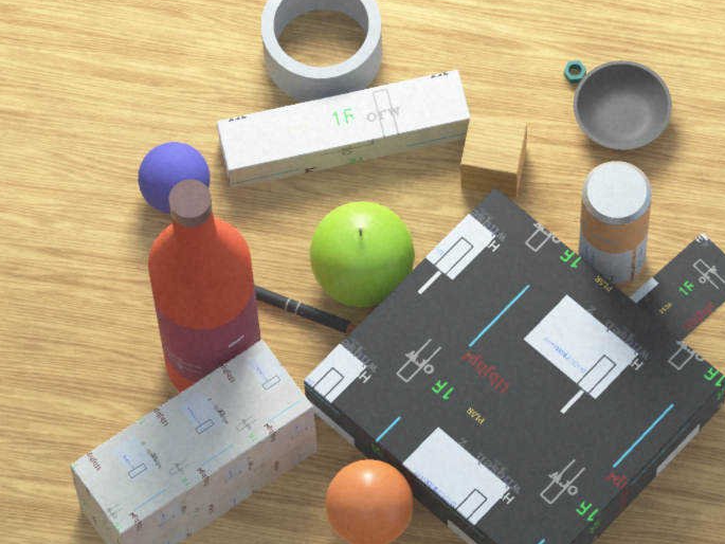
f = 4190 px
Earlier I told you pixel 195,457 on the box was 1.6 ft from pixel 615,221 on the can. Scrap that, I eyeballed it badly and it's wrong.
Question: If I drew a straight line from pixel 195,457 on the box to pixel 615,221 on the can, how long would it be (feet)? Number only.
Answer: 1.2

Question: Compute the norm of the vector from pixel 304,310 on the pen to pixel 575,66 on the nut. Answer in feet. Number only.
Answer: 1

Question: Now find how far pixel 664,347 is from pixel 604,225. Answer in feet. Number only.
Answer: 0.4

